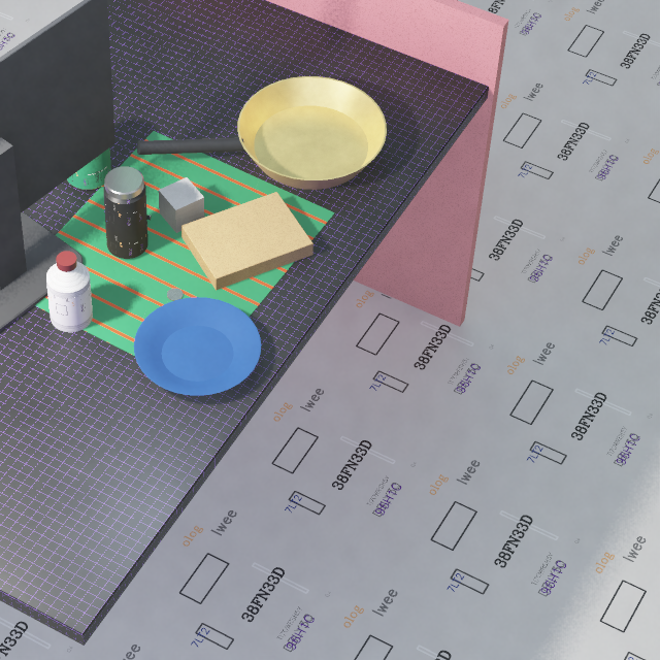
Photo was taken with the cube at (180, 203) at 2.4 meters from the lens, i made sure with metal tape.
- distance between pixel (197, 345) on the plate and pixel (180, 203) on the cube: 0.2 meters
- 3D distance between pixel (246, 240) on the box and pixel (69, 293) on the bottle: 0.25 meters
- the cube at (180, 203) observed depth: 2.4 meters
